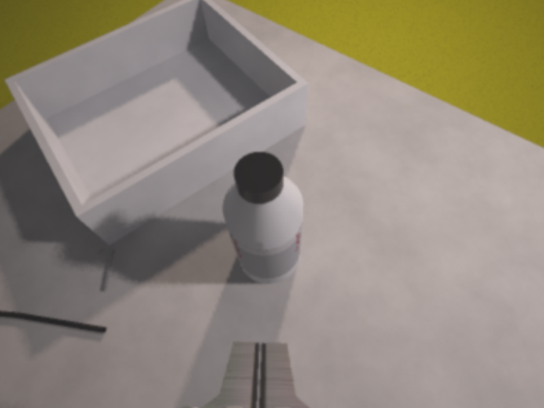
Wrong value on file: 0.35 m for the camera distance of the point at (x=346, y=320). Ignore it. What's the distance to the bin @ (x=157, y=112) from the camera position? About 0.42 m from the camera.
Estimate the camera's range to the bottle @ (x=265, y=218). It's about 0.22 m away.
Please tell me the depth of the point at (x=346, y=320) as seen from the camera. 0.29 m.
